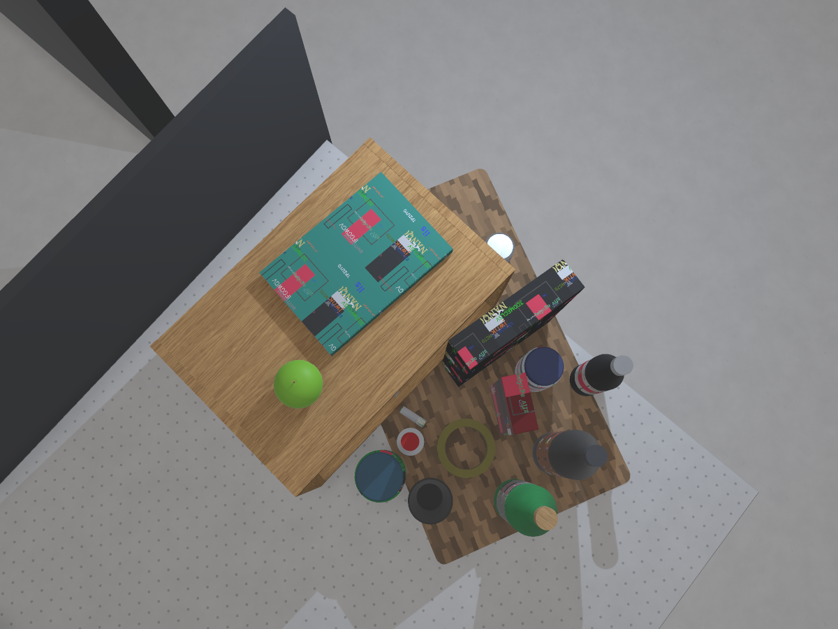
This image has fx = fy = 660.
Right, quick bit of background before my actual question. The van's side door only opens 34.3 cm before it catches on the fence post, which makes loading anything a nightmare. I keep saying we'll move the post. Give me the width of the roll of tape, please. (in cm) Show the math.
Distance ≈ 118.1 cm
Endpoints: (437, 448), (494, 448)
Span in the image = 494 - 437 = 57 px
True span = distance × span in the image / focal length = 118.1 × 57 / 660 = 10.2 cm
